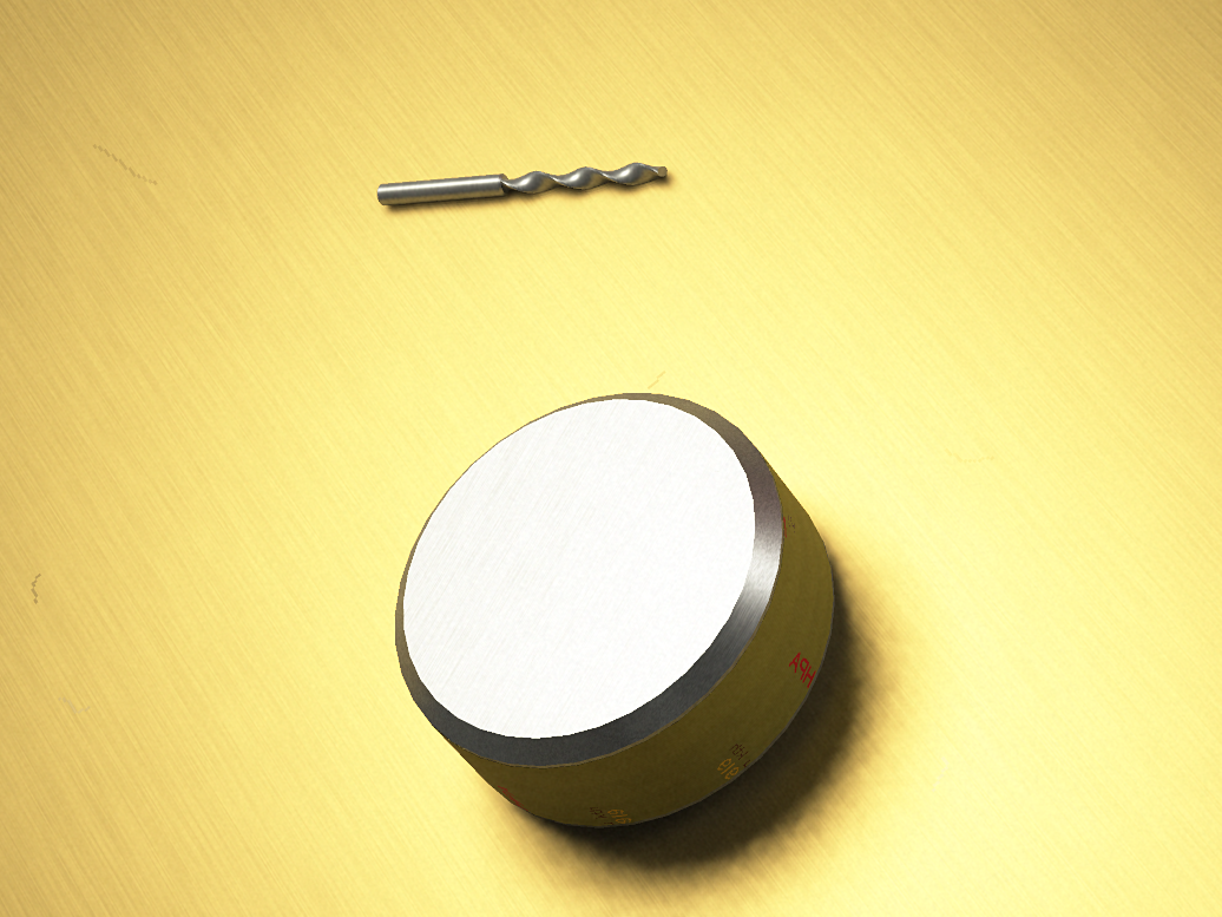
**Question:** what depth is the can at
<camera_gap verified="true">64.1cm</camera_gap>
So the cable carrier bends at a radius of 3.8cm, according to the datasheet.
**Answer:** 64.1cm

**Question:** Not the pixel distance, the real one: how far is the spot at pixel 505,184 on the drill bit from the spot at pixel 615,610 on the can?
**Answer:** 10.6cm

